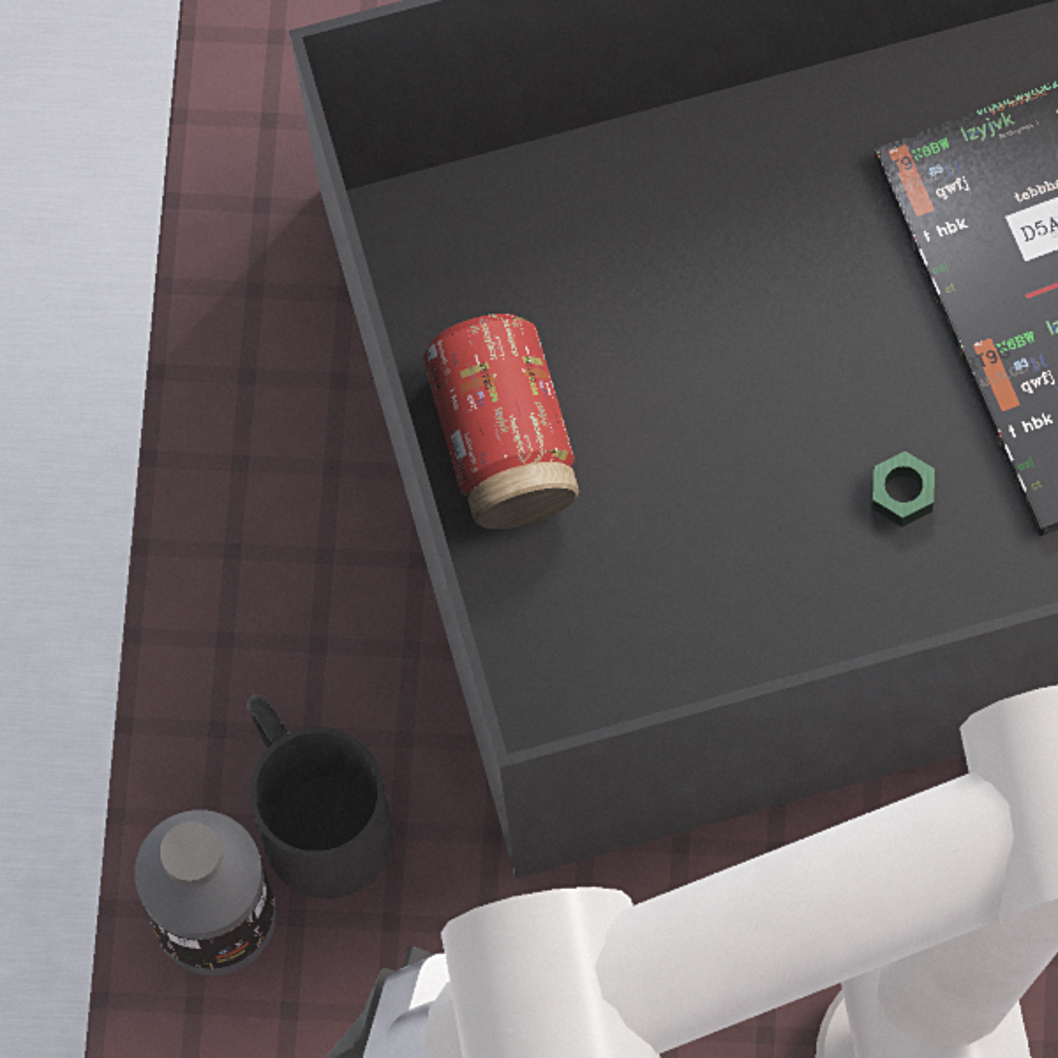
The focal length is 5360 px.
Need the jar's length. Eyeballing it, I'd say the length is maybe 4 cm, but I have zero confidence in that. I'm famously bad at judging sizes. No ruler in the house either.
11 cm
